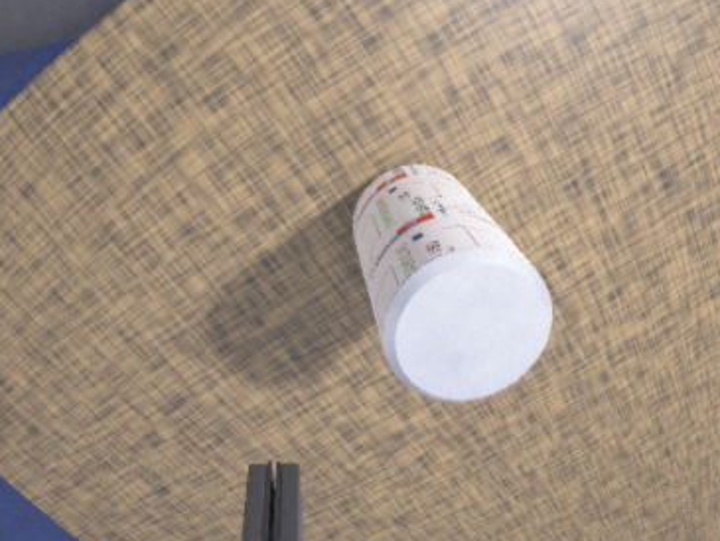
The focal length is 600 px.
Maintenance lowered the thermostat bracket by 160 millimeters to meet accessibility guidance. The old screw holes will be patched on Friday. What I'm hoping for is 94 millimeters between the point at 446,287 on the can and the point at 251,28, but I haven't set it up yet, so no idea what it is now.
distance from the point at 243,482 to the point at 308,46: 286 millimeters
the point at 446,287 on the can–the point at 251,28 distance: 164 millimeters
